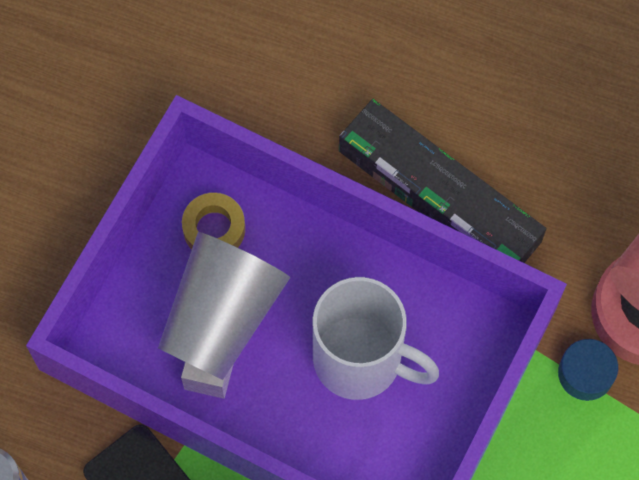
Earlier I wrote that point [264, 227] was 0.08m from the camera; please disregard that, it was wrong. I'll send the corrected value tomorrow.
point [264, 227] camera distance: 1.61m
